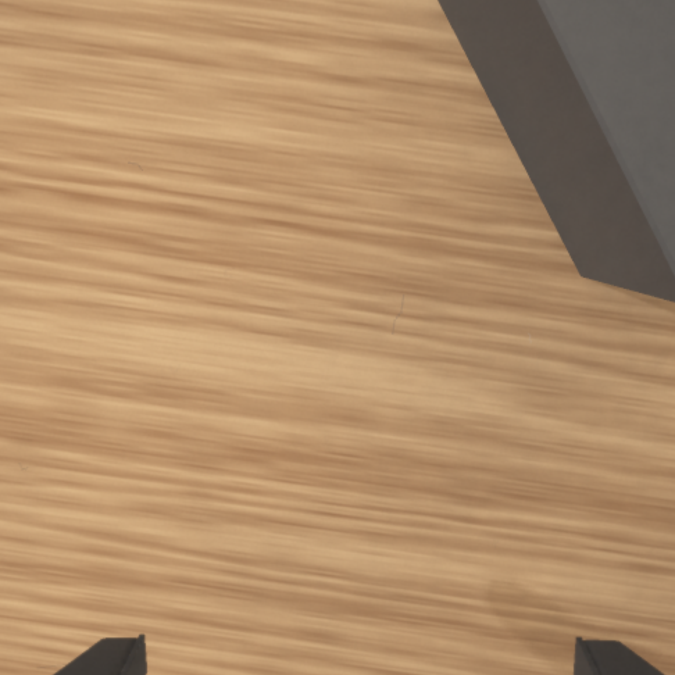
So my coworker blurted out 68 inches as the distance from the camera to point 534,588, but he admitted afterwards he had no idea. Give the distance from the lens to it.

~8.3 inches

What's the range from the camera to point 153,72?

~7.5 inches

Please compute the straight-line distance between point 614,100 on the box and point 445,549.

~5.3 inches

